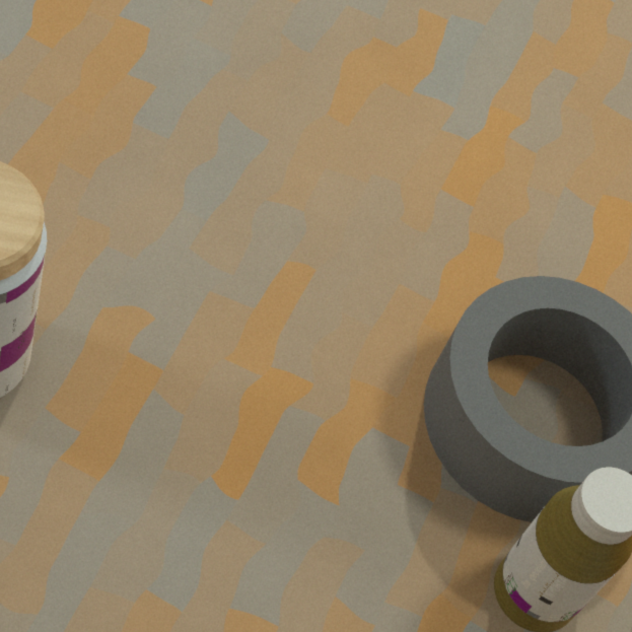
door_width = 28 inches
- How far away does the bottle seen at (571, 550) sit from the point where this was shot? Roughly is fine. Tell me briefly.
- Its depth is about 28 inches.
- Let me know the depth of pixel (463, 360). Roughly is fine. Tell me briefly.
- Somewhere near 31 inches.
